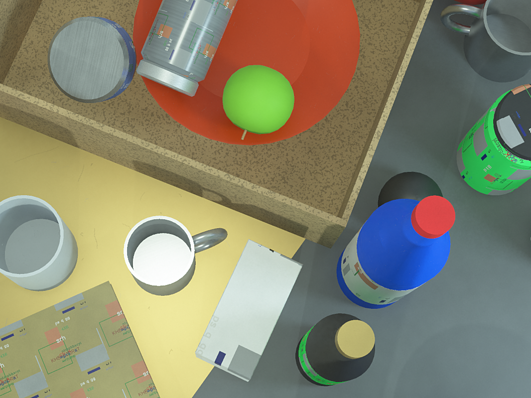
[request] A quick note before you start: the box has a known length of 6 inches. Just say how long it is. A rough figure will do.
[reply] 6 inches
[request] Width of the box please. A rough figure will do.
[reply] 3 inches
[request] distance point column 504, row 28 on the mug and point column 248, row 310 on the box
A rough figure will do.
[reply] 21 inches
